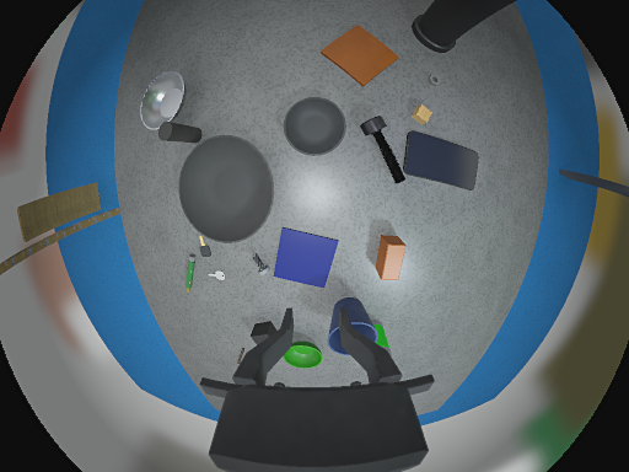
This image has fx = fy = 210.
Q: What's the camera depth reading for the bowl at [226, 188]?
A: 33.1 cm
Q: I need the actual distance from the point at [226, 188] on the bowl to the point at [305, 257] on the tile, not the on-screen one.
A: 18.6 cm
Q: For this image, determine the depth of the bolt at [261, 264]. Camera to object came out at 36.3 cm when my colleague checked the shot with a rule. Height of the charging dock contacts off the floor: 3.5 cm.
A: 36.3 cm
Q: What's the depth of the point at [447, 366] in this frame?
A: 49.5 cm
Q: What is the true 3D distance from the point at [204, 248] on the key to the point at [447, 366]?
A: 80 cm
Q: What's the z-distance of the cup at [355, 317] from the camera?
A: 32.4 cm
